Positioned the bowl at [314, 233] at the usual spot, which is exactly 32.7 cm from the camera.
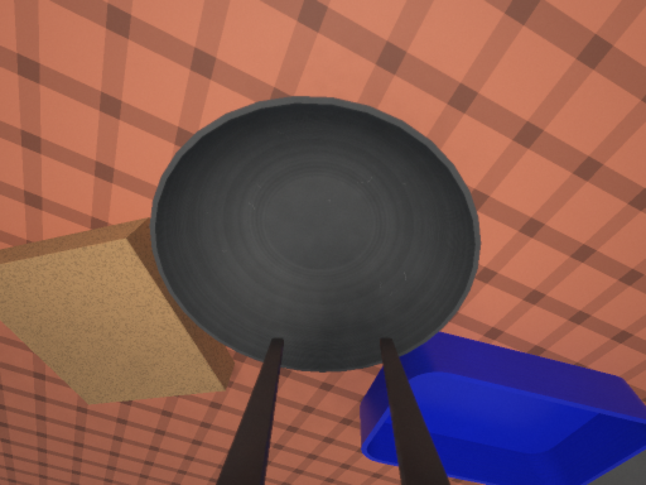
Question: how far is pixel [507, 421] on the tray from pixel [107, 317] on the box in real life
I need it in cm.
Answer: approx. 55.7 cm

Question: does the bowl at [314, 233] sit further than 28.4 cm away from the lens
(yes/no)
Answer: yes

